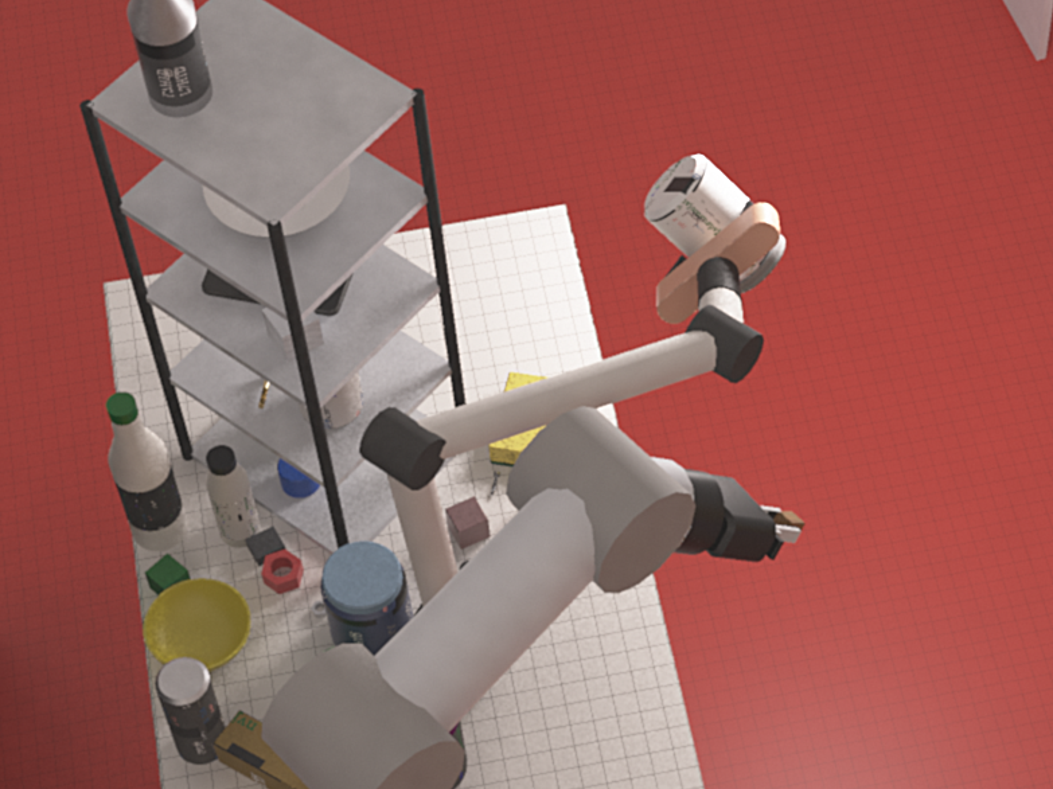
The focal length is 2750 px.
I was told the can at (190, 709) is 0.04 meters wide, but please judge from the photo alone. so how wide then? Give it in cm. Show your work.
Distance ≈ 269.7 cm
Edge pixels: (167, 719), (217, 702)
Size in pixels = √((217 - 167)² + (719 - 702)²) = 53 px
Real size = distance × size in pixels / focal length = 269.7 × 53 / 2750 = 5.2 cm
